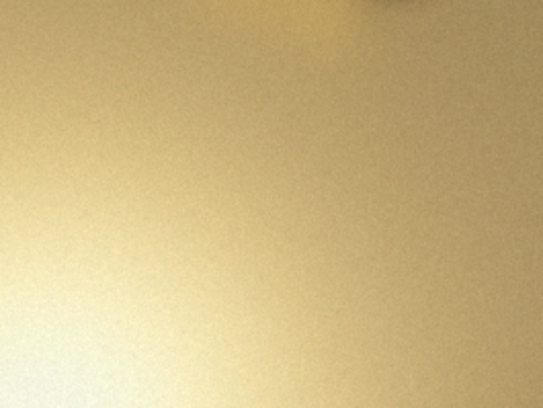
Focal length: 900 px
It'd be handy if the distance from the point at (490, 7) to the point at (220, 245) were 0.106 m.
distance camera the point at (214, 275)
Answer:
0.259 m.
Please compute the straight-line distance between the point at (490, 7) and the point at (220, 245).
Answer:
0.115 m.
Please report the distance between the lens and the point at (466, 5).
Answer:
0.291 m.
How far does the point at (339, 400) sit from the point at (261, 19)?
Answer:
0.126 m.
